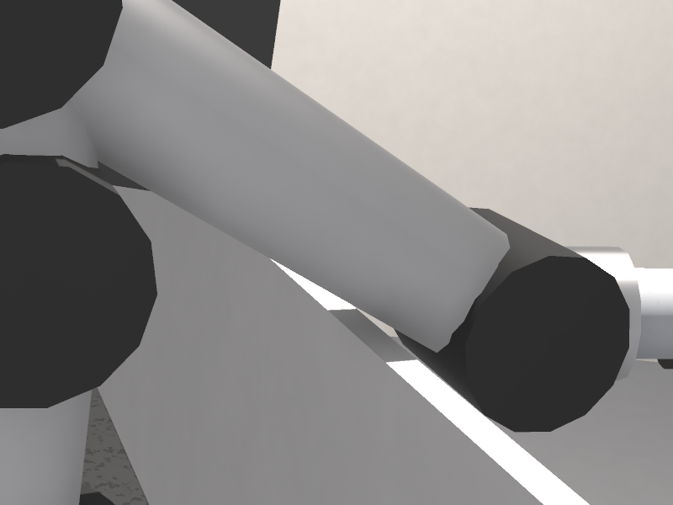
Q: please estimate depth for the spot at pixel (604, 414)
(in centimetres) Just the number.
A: 368.8
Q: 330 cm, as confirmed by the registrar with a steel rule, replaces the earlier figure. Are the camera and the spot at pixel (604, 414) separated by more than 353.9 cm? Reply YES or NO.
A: NO
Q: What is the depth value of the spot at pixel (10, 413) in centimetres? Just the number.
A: 41.7
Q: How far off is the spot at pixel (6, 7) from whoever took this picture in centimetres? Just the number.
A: 36.4
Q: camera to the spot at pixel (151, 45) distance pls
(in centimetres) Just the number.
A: 41.1
